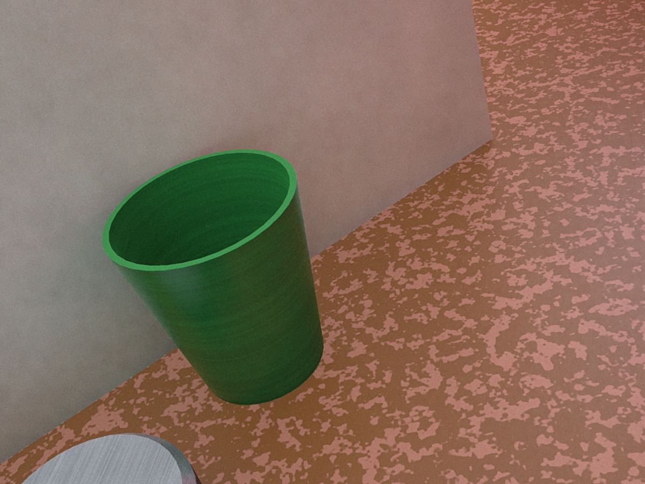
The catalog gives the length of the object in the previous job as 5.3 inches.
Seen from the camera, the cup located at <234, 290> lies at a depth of 12.3 inches.
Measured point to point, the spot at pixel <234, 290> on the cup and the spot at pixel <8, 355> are 4.7 inches apart.
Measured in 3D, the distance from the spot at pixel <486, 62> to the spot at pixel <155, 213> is 12.2 inches.
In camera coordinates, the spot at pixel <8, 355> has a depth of 14.1 inches.
